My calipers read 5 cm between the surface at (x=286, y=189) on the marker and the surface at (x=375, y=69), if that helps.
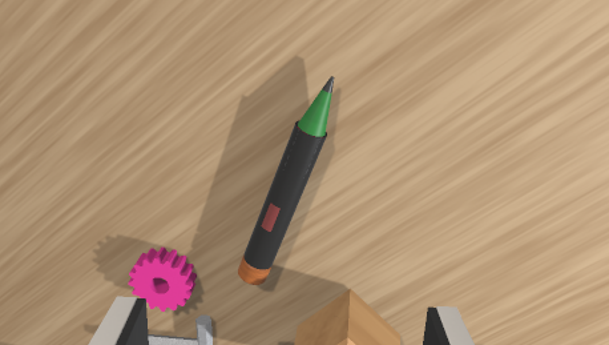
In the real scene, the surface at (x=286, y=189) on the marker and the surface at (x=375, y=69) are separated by 5 cm, point to point.
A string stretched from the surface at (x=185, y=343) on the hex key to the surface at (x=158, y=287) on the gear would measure 3 cm.
